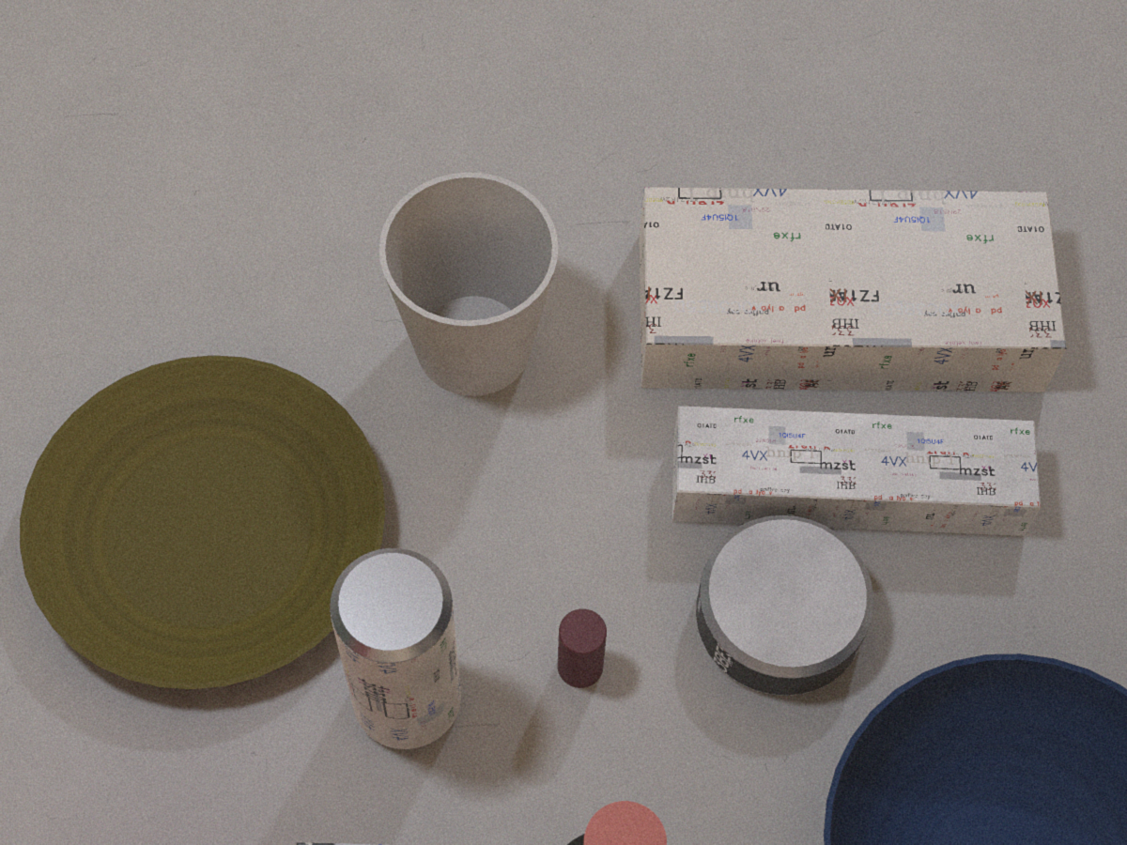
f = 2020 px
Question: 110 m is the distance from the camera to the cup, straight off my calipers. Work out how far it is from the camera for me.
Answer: Roughly 107.3 centimeters. The 110 m figure must have the wrong number or unit.

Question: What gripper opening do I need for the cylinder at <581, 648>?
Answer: Approximately 2.2 centimeters.

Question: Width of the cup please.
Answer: Approximately 8.4 centimeters.

